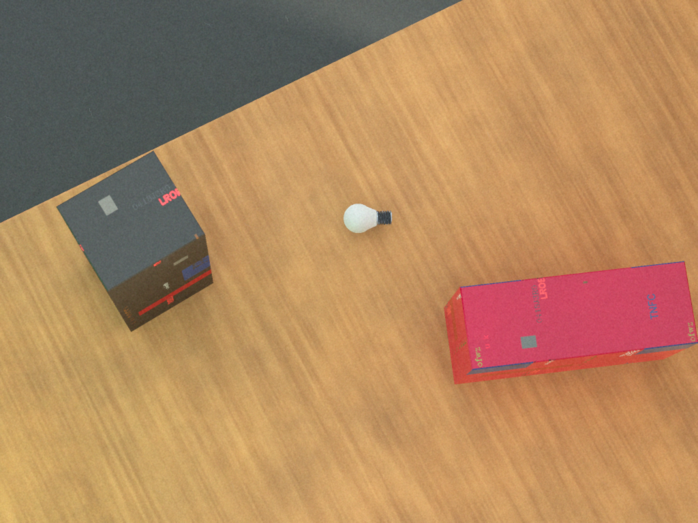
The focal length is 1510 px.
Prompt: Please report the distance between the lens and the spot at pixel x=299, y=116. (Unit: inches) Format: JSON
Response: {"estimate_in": 47.1}

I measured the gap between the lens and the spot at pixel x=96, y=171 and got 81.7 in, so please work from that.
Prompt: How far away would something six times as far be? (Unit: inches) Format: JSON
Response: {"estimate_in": 490.2}

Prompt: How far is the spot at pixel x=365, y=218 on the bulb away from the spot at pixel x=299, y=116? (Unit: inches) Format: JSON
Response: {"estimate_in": 4.3}

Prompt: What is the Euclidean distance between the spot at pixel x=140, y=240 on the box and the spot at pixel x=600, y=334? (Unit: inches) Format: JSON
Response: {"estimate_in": 14}

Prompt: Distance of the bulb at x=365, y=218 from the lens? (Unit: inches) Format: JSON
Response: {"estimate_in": 48.2}

